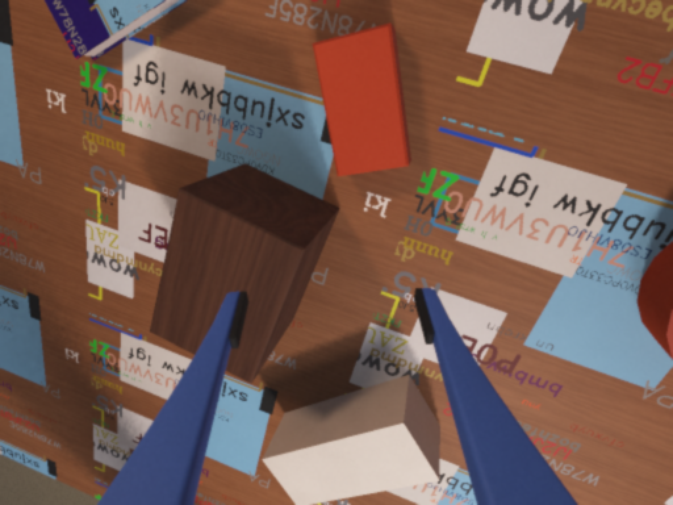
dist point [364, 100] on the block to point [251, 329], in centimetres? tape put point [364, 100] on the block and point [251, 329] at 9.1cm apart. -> 9.1 cm
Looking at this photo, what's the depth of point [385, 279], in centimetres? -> about 17.7 cm
